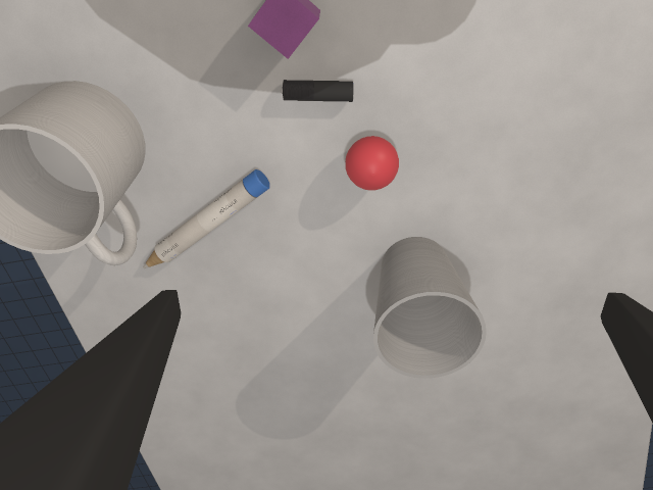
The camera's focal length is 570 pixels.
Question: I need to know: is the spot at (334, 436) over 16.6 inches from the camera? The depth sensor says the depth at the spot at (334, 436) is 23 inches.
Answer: Yep

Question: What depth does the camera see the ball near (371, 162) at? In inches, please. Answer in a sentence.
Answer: It's 15.3 inches away.

